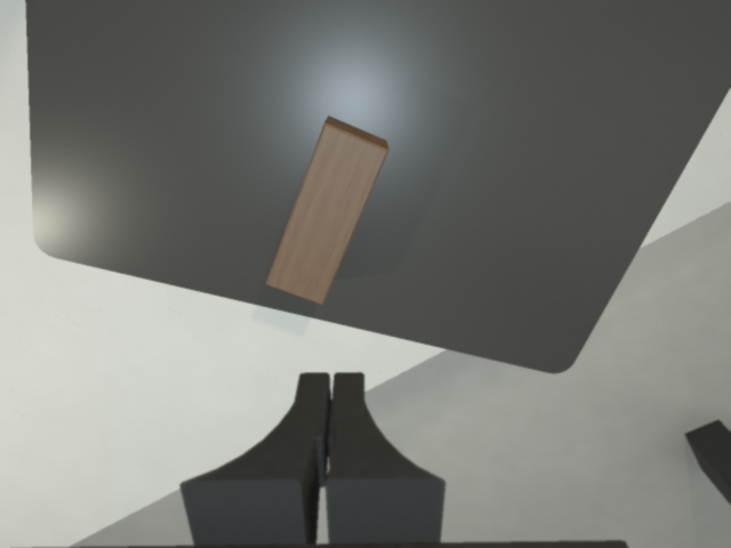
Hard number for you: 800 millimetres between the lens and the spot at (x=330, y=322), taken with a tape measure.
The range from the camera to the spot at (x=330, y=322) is 800 millimetres.
